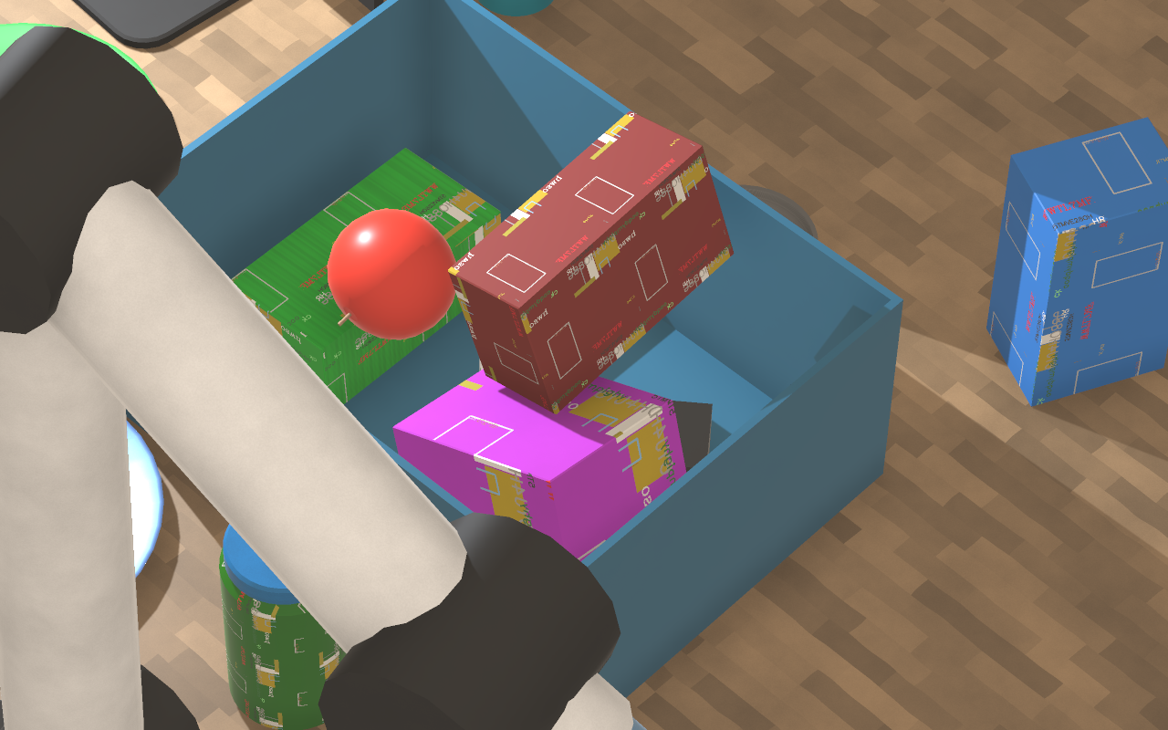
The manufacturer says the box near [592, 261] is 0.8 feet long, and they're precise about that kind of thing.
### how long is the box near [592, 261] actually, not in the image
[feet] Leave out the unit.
0.8

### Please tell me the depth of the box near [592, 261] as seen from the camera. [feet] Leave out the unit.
10.9

